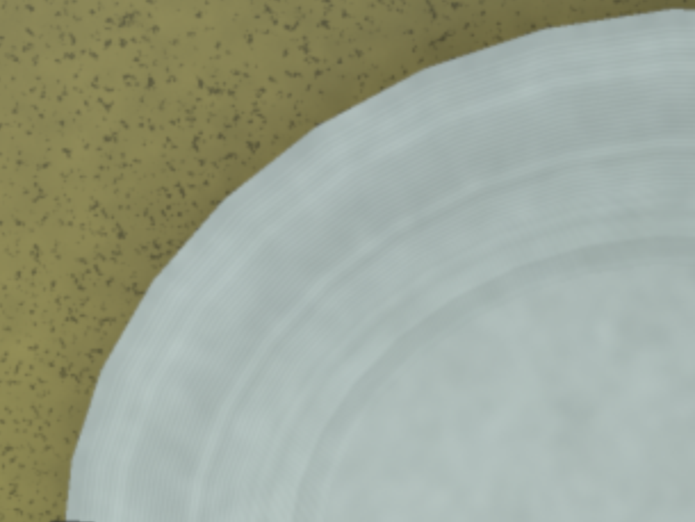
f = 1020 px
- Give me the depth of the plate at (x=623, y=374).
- 22.8 cm
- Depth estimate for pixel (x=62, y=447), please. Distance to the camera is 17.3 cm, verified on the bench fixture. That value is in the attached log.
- 17.3 cm
